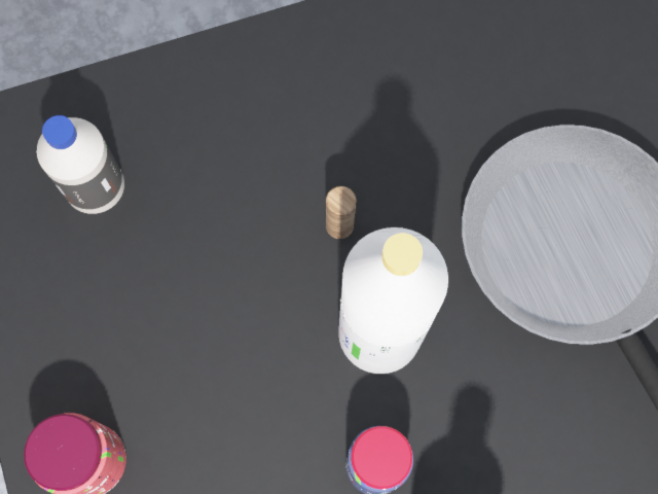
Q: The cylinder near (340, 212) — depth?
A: about 988 mm
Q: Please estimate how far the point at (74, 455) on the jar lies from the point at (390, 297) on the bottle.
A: about 334 mm
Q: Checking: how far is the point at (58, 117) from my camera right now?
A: about 942 mm
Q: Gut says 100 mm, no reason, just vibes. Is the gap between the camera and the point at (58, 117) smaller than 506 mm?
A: no
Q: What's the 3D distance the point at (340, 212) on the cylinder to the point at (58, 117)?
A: about 289 mm
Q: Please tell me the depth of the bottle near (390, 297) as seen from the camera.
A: about 780 mm
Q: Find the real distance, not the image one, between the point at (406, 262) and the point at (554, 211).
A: about 388 mm
